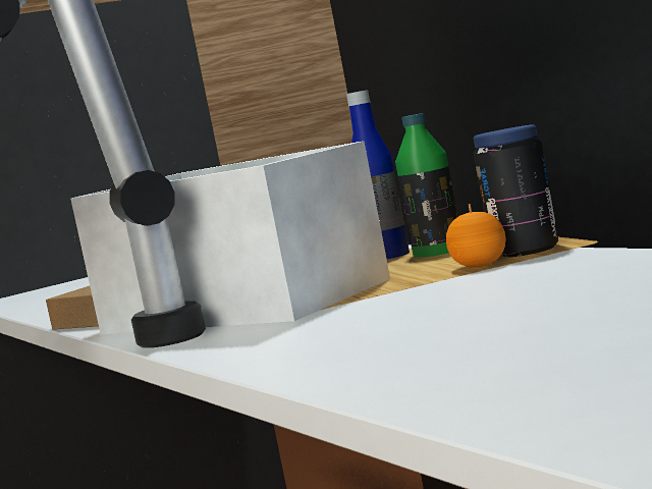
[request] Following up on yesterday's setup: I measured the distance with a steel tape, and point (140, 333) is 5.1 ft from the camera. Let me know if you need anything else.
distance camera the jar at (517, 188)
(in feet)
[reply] approx. 5.6 ft
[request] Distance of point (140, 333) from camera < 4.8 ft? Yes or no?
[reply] no
